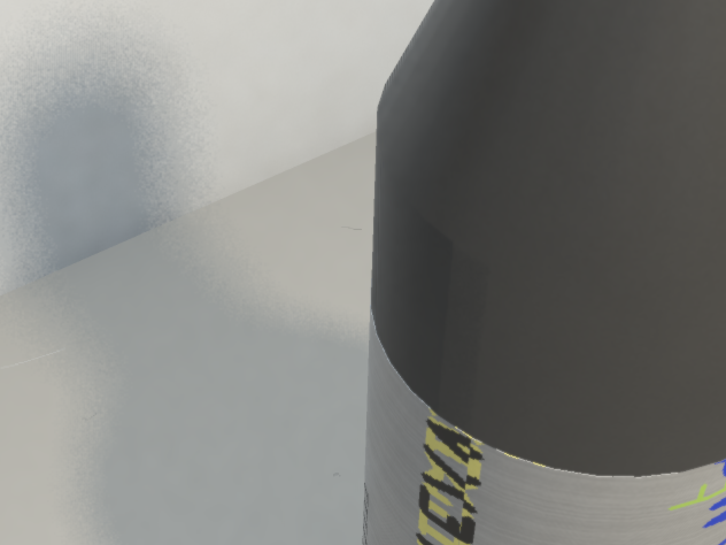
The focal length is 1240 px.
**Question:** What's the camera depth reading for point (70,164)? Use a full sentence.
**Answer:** The camera sees point (70,164) at a depth of 0.411 m.

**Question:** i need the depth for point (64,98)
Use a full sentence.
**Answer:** The camera is separated from point (64,98) by 0.395 m.

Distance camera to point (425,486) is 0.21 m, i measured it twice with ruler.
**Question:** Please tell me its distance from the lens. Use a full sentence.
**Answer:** The camera sees point (425,486) at a depth of 0.21 m.

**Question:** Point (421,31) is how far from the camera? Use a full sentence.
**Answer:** The range from the camera to point (421,31) is 0.184 m.

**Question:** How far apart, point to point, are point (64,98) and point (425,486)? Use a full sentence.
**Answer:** A straight line from point (64,98) to point (425,486) would be 0.237 m long.

